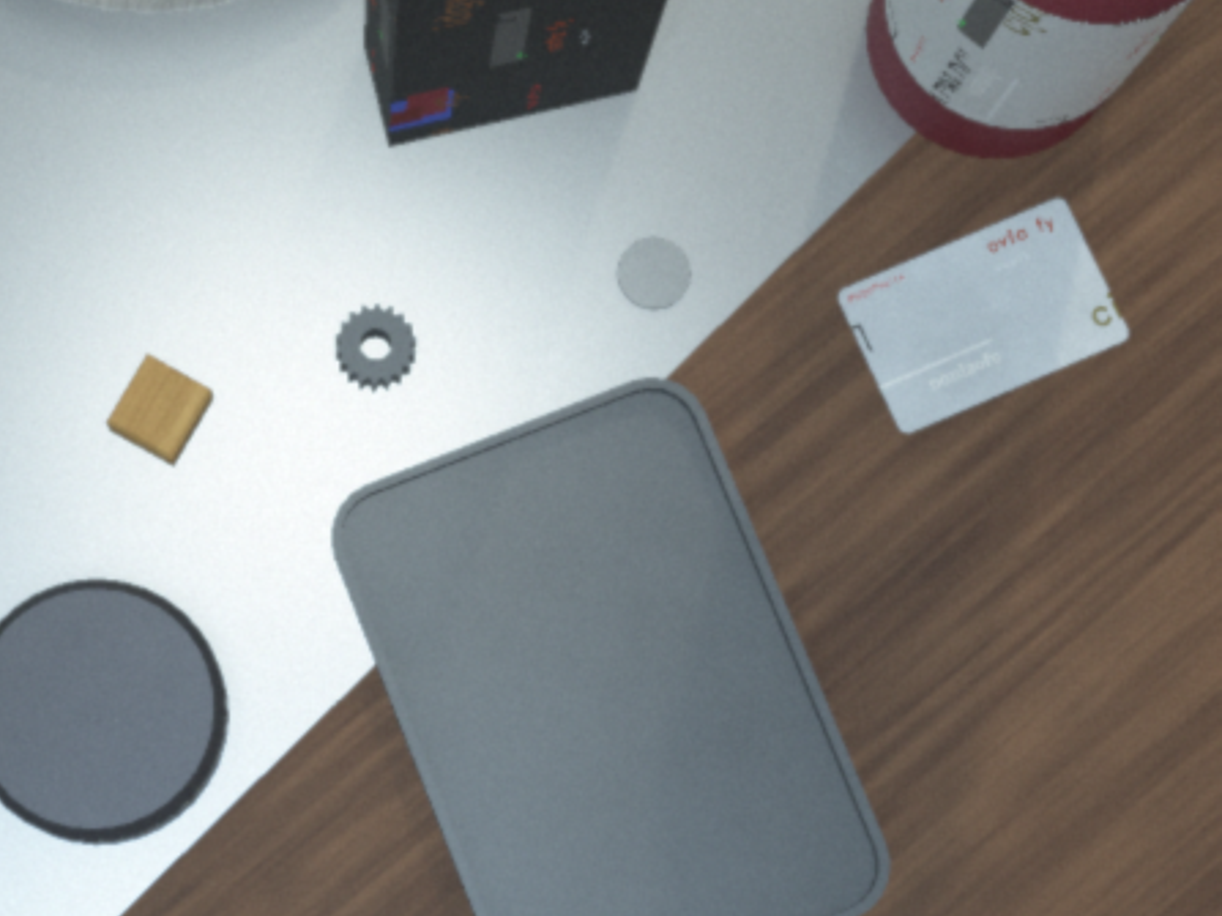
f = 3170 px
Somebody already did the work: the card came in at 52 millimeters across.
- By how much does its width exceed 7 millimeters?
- 45 millimeters.
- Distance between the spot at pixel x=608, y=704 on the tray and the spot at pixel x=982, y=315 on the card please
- Around 184 millimeters.
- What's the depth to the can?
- Around 1015 millimeters.
